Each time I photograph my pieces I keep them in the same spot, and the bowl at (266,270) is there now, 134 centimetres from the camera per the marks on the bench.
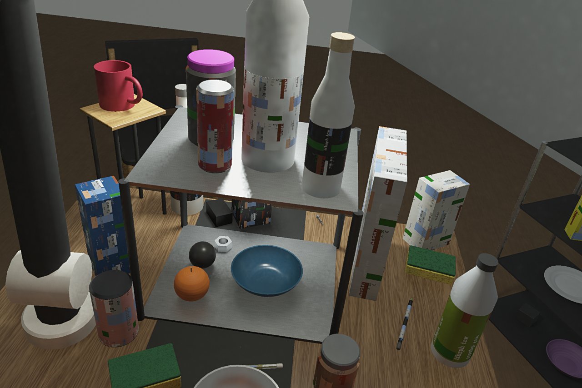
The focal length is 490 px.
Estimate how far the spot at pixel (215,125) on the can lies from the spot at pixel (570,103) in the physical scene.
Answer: 447.3 centimetres
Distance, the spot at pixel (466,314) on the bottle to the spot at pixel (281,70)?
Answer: 64.3 centimetres
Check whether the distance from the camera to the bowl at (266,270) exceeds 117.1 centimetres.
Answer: Yes
